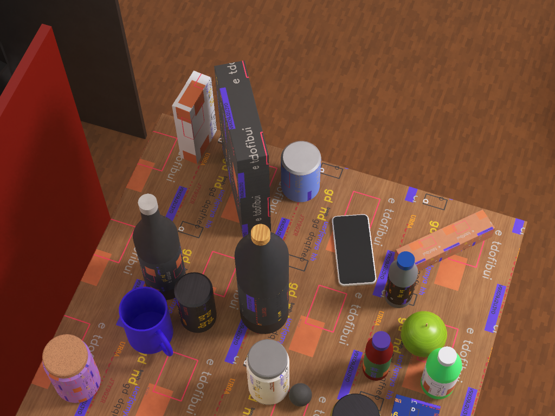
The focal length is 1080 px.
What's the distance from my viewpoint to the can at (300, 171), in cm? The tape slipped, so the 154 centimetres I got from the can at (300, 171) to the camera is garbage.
196

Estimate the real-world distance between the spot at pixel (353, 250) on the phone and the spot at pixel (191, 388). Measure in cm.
39

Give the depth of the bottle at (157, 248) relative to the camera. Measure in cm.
179

